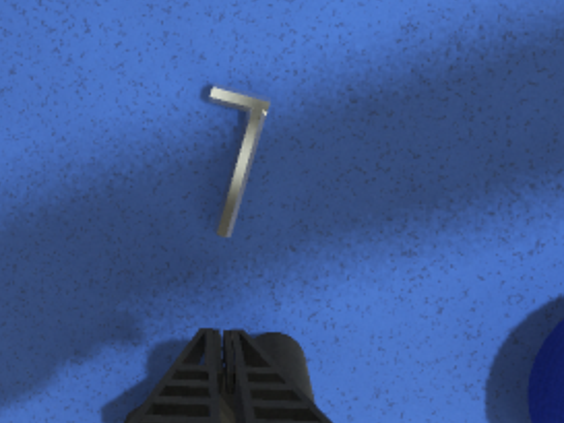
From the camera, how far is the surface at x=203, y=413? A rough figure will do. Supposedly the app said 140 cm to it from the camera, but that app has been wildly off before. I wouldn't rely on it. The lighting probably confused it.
10 cm
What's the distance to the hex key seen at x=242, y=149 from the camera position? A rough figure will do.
18 cm
